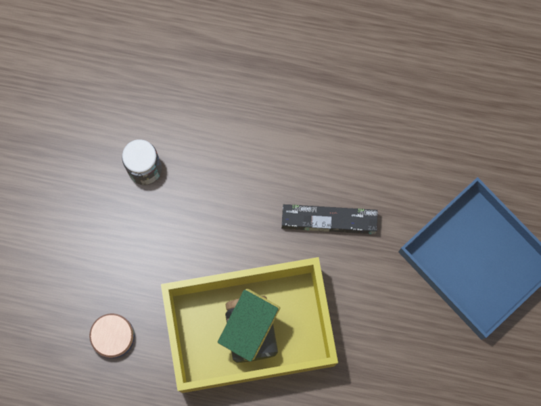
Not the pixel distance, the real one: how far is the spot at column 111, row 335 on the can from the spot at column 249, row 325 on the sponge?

0.28 m.

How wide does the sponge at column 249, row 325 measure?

0.07 m.

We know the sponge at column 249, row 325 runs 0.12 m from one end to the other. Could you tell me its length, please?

0.12 m.

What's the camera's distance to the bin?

2.47 m.

